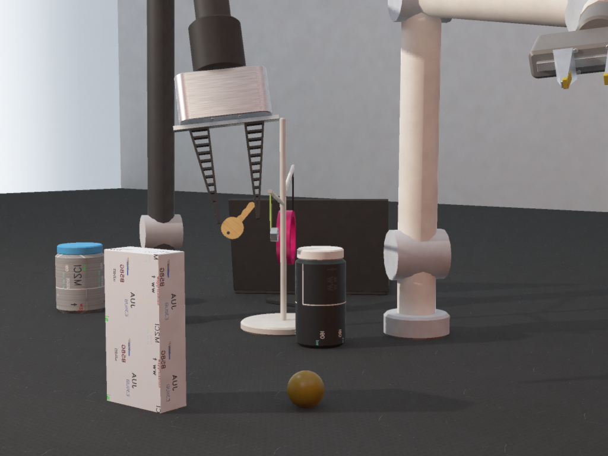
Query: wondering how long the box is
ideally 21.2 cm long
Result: approximately 18.5 cm
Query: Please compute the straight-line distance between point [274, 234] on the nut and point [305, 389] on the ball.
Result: approximately 38.2 cm
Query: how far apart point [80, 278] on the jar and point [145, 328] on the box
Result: approximately 68.6 cm
